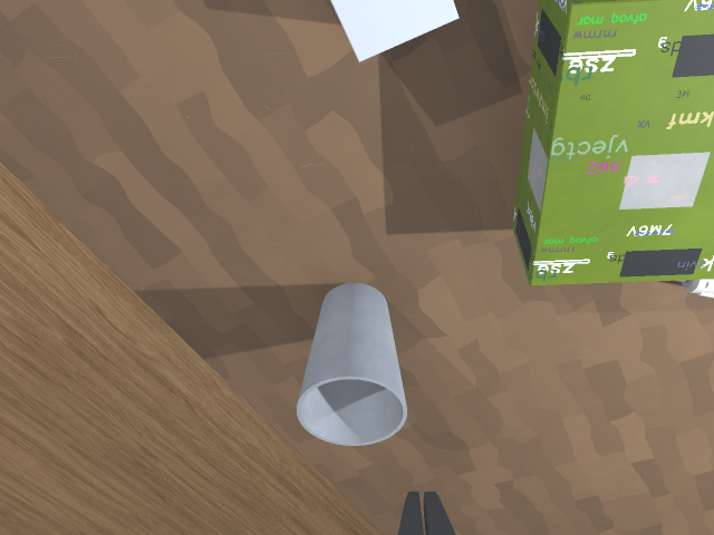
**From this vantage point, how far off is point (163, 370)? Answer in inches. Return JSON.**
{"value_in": 79.6}

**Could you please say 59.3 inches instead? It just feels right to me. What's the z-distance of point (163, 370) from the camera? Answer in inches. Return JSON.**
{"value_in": 79.6}

